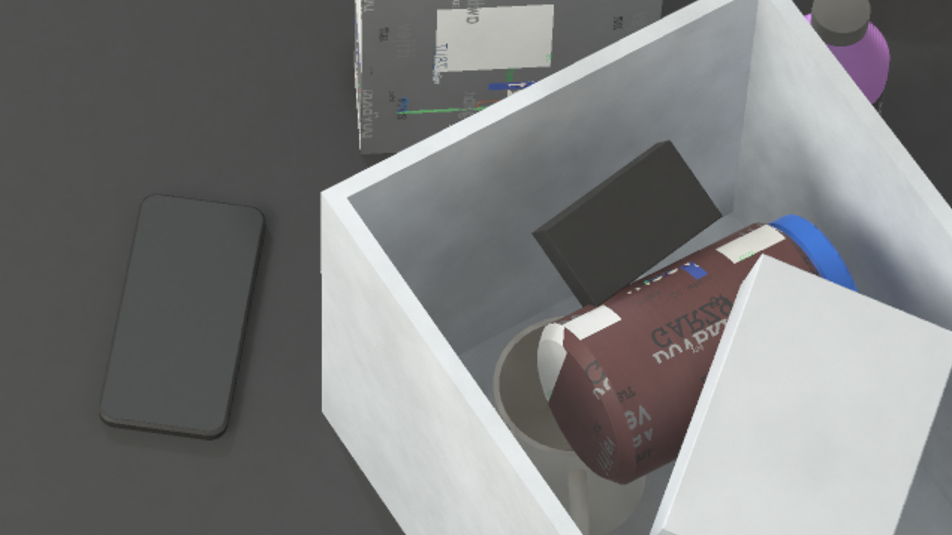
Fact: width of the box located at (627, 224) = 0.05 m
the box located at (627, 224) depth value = 2.73 m.
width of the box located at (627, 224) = 0.05 m.
